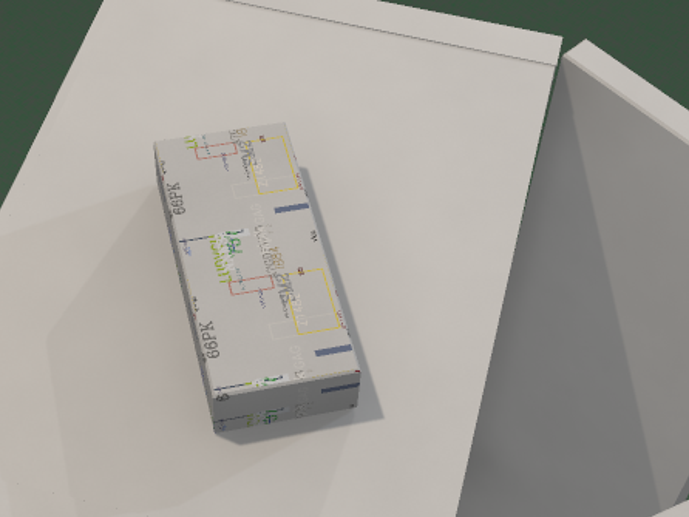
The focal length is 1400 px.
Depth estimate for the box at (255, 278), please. The camera is 45.1 centimetres from the box at (255, 278).
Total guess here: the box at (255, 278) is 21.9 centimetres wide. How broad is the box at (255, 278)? Roughly 4.7 centimetres.
